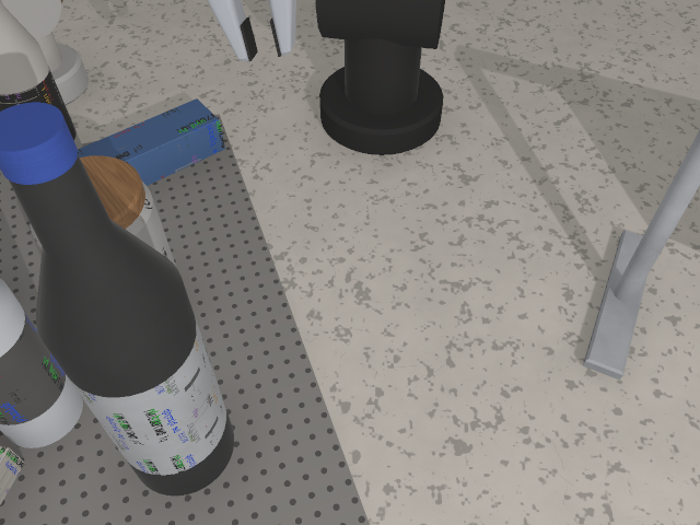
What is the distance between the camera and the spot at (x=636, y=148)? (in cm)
69.5
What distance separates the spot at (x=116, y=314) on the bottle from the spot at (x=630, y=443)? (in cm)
38.6
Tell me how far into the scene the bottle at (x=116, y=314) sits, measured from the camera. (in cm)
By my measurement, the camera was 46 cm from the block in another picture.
30.2
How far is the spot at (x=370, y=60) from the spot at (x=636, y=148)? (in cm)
31
